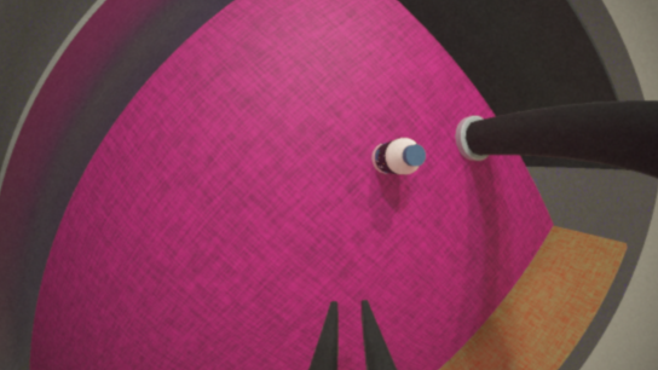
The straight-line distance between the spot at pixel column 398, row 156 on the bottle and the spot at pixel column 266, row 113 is 22 centimeters.
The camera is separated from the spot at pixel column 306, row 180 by 43 centimeters.
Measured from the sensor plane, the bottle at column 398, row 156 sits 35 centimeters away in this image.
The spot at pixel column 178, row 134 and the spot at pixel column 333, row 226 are 32 centimeters apart.
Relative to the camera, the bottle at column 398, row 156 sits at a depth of 35 centimeters.
